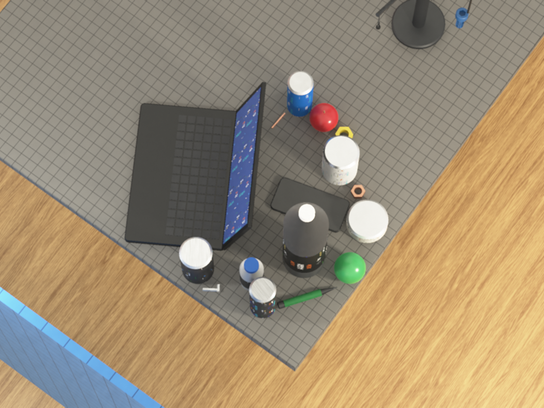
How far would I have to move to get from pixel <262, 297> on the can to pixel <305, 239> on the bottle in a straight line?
Approx. 0.16 metres
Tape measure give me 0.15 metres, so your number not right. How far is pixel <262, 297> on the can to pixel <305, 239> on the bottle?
0.15 metres
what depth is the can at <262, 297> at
Approx. 3.19 metres
